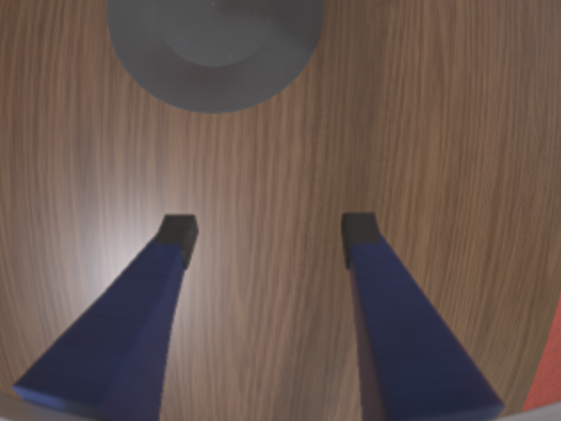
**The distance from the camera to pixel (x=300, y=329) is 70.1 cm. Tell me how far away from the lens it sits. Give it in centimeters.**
Along the camera's viewing axis, pixel (x=300, y=329) is 70.1 cm out.

